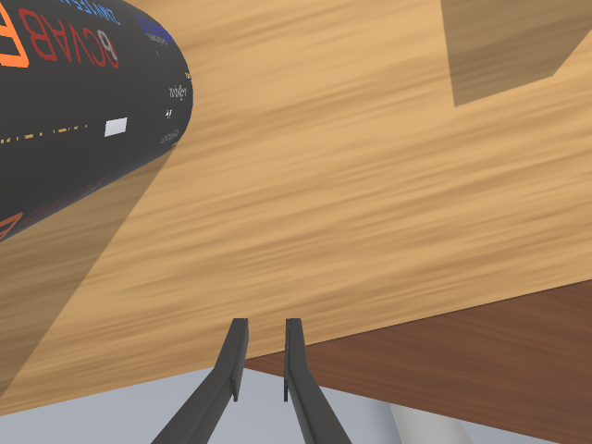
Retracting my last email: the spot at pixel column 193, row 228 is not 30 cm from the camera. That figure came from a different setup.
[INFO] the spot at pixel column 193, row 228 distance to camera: 17.6 cm.
